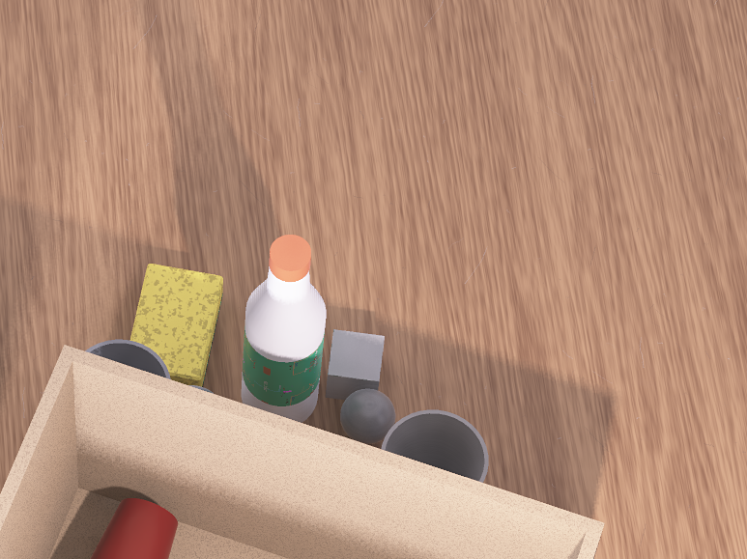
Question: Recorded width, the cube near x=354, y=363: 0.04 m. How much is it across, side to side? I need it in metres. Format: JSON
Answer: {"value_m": 0.04}

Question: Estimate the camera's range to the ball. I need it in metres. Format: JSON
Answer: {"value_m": 2.57}

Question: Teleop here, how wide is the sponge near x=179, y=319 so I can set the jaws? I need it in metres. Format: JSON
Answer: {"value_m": 0.06}

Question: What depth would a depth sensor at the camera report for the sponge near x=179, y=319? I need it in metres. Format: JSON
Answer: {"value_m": 2.63}

